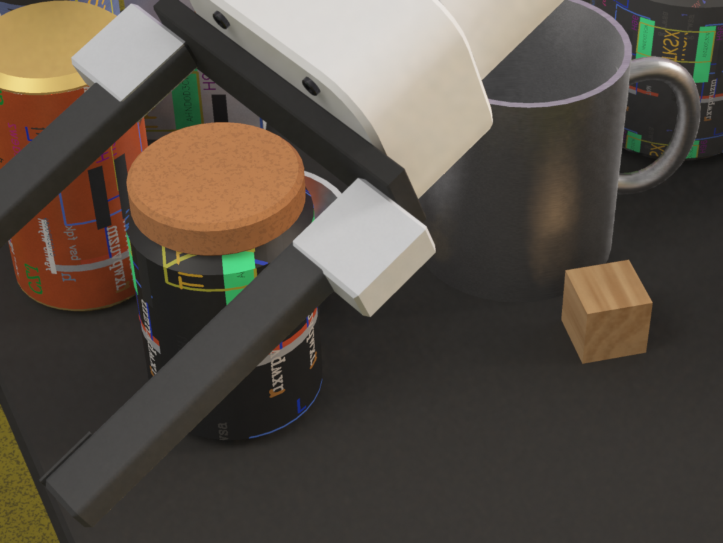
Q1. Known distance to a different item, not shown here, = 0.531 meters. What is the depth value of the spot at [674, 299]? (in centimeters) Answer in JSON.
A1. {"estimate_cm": 68.7}

